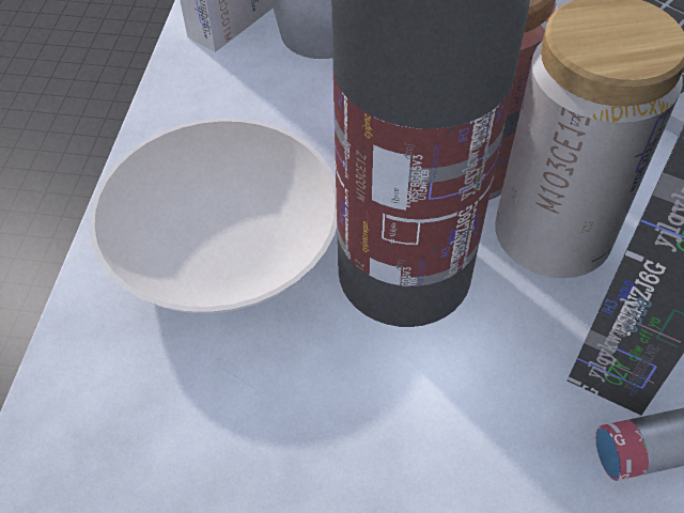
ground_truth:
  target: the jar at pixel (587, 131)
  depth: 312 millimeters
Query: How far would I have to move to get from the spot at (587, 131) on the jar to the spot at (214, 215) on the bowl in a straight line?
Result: ~194 millimeters
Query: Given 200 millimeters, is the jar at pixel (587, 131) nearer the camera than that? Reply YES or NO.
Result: NO
